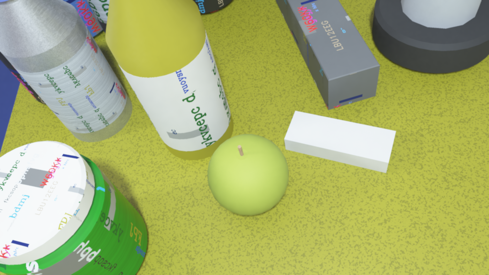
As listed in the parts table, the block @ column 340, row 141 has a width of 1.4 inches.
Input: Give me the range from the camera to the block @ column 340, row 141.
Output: 13.4 inches
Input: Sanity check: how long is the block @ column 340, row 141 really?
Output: 3.3 inches
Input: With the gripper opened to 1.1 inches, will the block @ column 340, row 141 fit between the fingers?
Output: no
